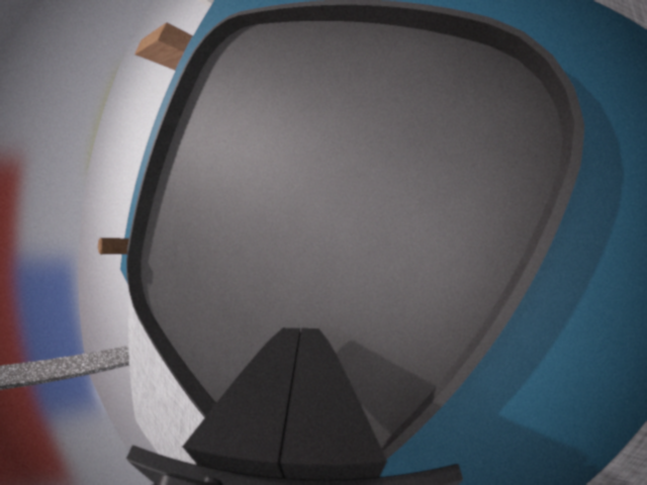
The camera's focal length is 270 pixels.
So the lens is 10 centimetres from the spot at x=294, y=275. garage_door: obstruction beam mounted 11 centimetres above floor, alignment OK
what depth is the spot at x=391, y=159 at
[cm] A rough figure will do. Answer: 8
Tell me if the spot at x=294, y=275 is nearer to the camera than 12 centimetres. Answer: Yes
